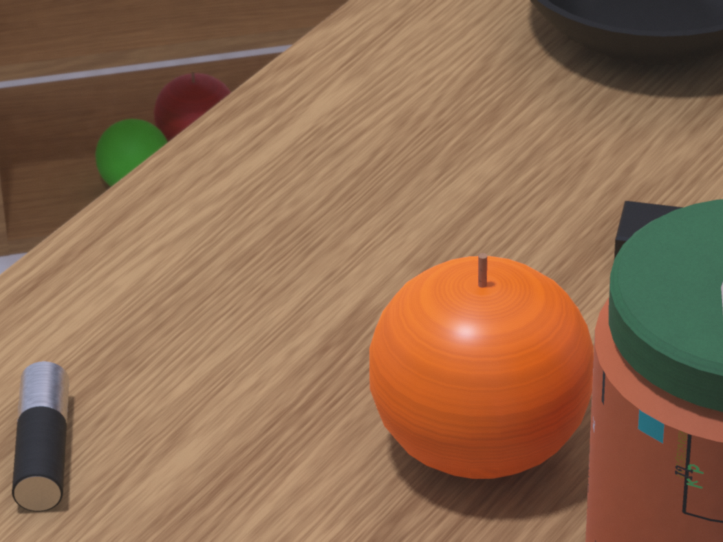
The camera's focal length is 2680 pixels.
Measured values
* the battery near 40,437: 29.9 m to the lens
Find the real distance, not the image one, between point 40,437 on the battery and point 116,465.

1 inch

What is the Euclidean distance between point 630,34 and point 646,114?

1.2 inches

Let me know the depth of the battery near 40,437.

About 29.9 inches, going by the photo. Is 29.9 m a typo?

